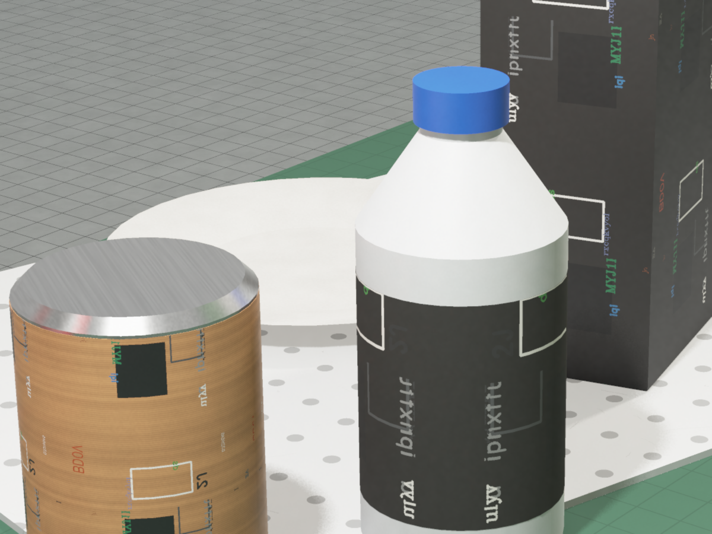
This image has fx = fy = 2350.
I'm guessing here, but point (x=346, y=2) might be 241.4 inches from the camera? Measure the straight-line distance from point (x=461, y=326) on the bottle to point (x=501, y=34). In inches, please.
6.8 inches.
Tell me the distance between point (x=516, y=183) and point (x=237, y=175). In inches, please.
133.2 inches.
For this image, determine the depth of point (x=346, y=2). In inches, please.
205 inches.
